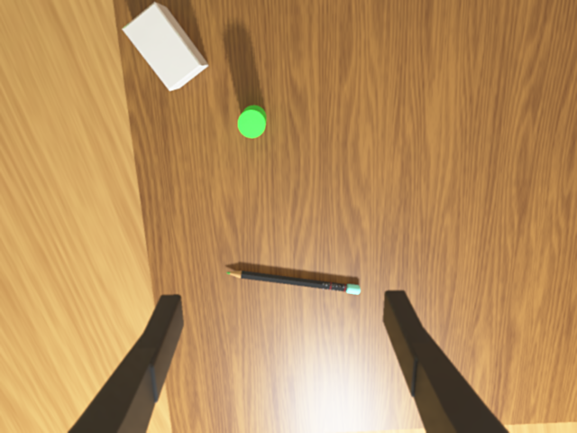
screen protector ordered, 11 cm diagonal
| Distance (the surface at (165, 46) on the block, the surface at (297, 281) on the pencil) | 21 cm |
